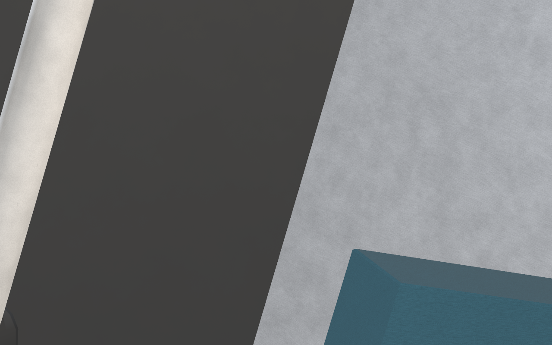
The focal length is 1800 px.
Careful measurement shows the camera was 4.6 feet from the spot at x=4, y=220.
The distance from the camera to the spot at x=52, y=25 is 4.5 feet.
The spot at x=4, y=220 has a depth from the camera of 4.6 feet.
